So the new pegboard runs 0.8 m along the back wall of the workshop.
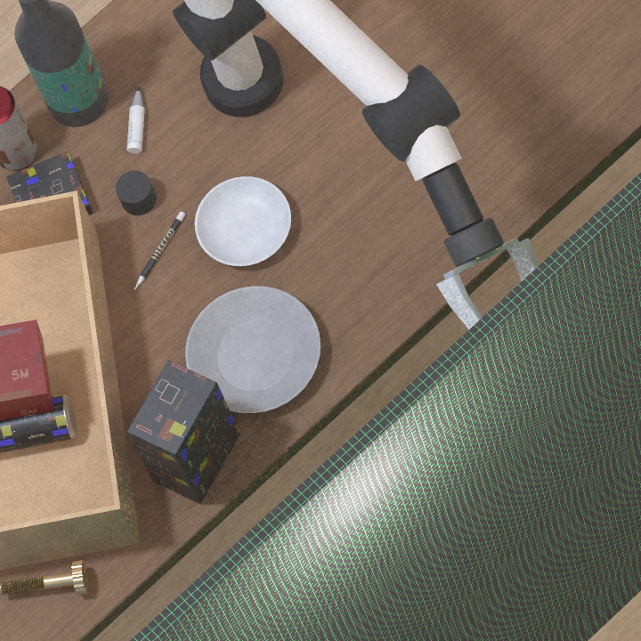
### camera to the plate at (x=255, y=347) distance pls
Its depth is about 4.46 m.

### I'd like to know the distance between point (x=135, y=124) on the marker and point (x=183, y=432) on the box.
I'd say 0.49 m.

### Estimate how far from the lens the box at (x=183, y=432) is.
4.26 m or so.

